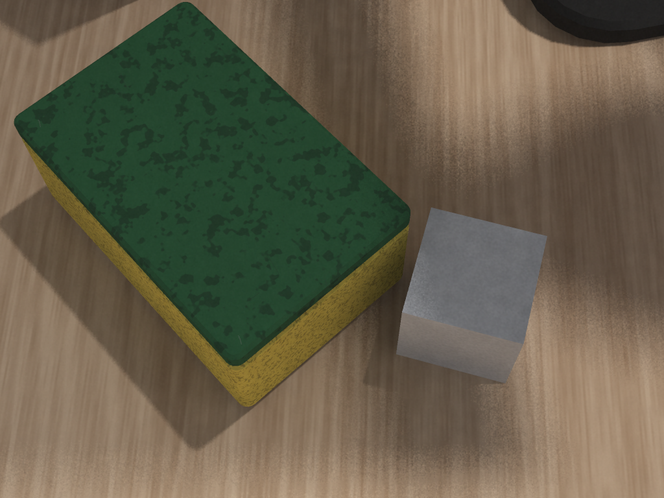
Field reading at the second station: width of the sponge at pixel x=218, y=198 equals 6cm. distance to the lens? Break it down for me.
Actual size ≈ 6.0 cm (given)
Opposite edges: (123, 273), (305, 109)
Apparent size = √((305 − 123)² + (273 − 109)²) = 245 px
Focal length ≈ 1020 px
Distance from the camera = focal length × actual size / apparent size = 1020 × 6.0 / 245 = 25.0 cm
